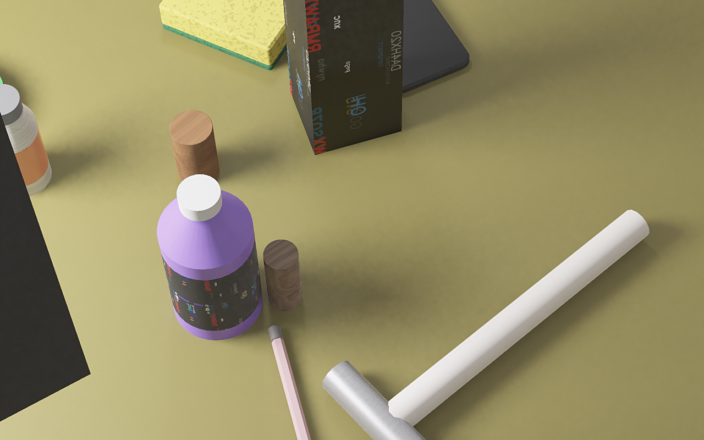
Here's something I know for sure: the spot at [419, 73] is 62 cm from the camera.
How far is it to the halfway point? Going by the figure you gave, it's 31 cm.
